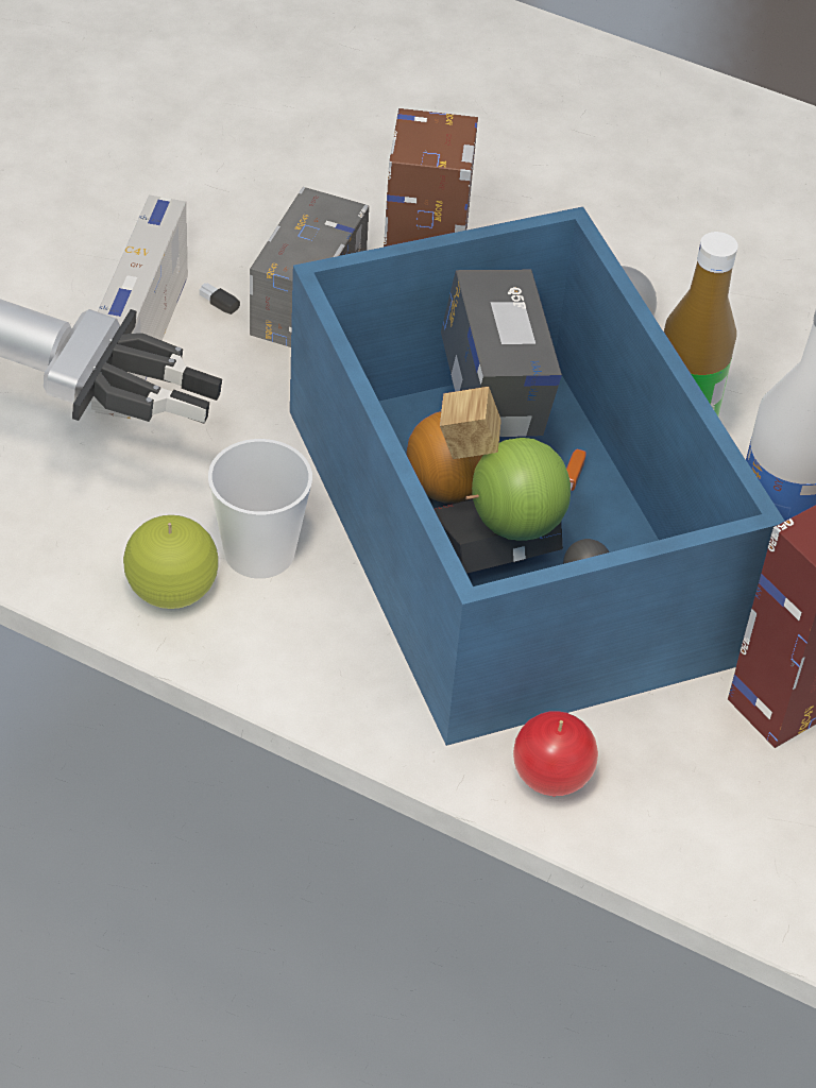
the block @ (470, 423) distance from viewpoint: 1.72 meters
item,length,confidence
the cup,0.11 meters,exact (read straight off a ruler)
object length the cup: 0.11 meters
